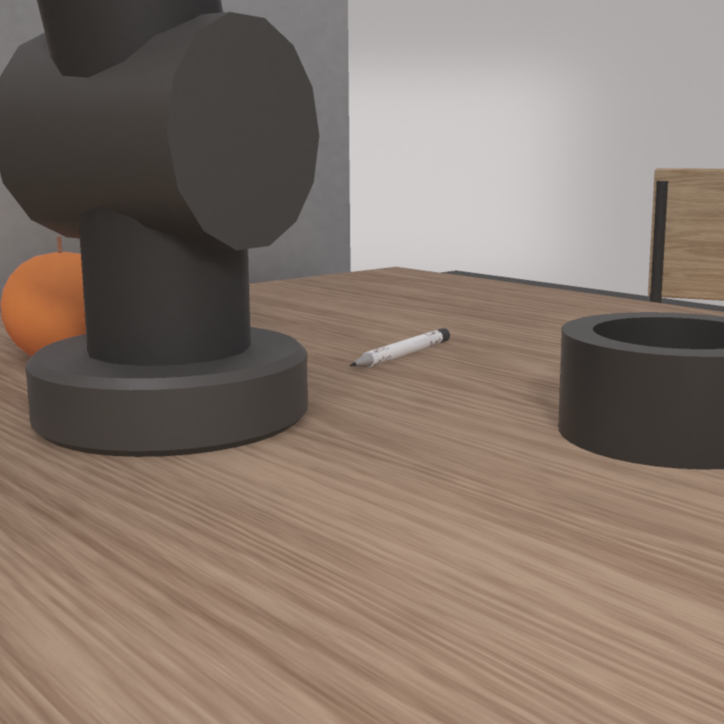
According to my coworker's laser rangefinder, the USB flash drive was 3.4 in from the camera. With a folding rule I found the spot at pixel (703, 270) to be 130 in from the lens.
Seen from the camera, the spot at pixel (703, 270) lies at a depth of 130 in.
